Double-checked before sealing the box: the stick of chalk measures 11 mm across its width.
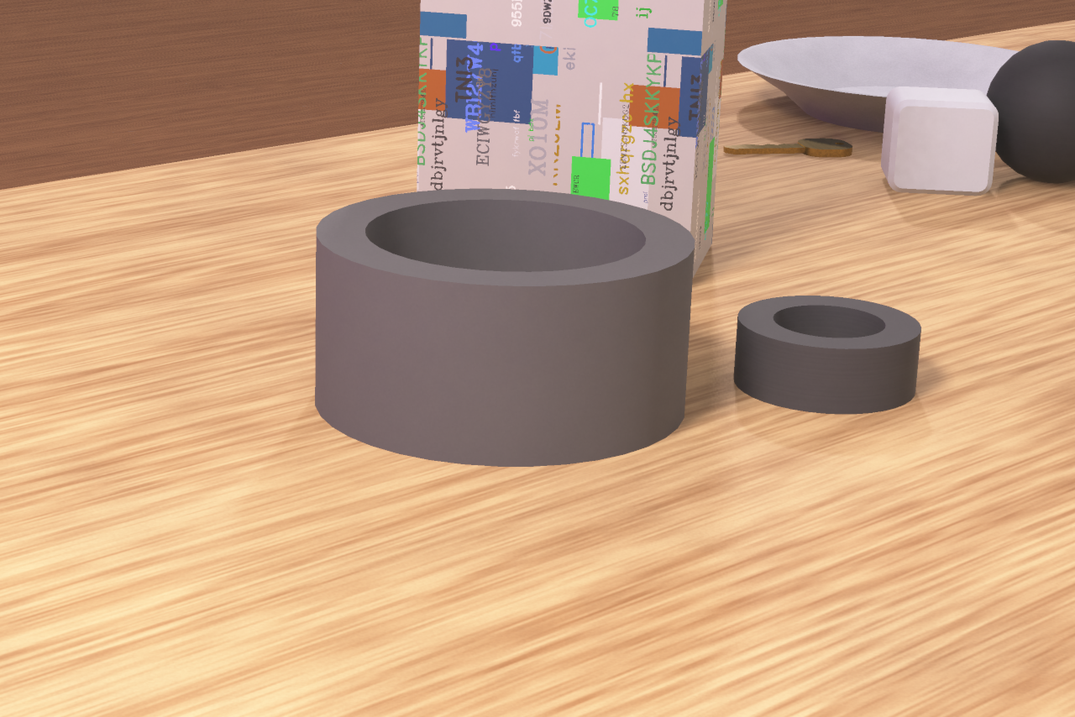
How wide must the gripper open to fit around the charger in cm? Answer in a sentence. The span of the charger from edge to edge is 4.3 cm.
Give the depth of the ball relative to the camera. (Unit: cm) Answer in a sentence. The camera depth at the ball is 87.2 cm.
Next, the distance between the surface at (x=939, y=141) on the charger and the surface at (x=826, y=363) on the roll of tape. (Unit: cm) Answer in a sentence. Going straight from the surface at (x=939, y=141) on the charger to the surface at (x=826, y=363) on the roll of tape covers 27.6 cm.
